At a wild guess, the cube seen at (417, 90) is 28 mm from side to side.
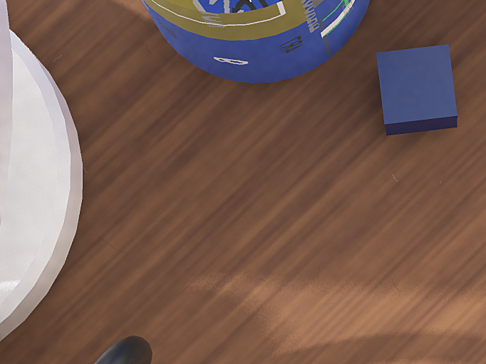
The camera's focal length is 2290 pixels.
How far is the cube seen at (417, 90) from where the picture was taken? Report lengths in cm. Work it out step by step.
True size ≈ 2.6 cm
Opposite edges: (381, 94), (453, 85)
Size in the image = √((453 - 381)² + (94 - 85)²) = 73 px
Depth = focal length × true size / size in the image = 2290 × 2.6 / 73 = 81.6 cm
